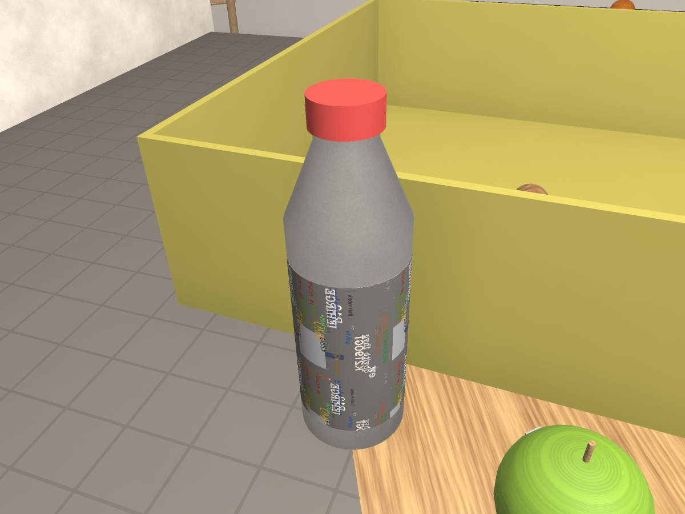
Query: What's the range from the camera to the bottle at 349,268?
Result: 22 cm.
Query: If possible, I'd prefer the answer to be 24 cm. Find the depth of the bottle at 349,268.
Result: 22 cm.
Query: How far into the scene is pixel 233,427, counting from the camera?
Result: 30 cm.
